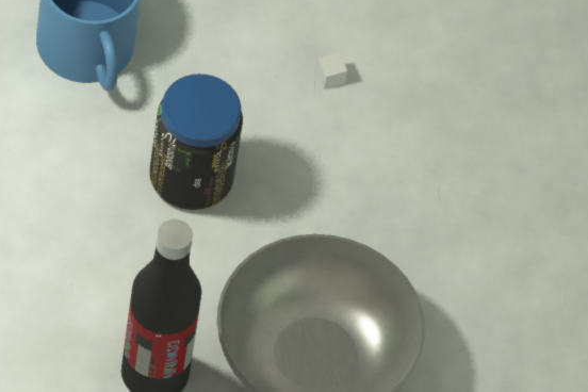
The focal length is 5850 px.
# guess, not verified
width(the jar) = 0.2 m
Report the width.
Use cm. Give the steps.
Distance ≈ 516.2 cm
Opposite edges: (154, 135), (237, 148)
Apparent size = √((237 - 154)² + (148 - 135)²) = 84 px
Actual size = distance × apparent size / focal length = 516.2 × 84 / 5850 = 7.4 cm
